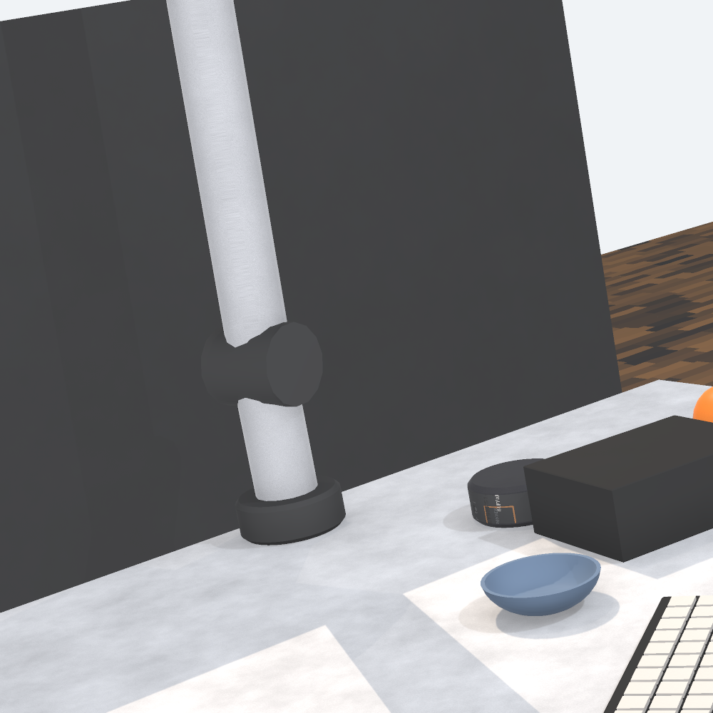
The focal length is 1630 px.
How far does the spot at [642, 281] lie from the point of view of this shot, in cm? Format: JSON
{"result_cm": 617.6}
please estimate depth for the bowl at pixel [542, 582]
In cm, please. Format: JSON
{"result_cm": 118.1}
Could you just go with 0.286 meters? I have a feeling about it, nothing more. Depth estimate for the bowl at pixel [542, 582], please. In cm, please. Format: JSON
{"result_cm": 118.1}
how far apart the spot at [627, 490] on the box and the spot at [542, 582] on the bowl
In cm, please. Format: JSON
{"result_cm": 9.6}
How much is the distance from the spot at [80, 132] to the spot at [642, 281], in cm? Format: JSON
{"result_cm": 490.8}
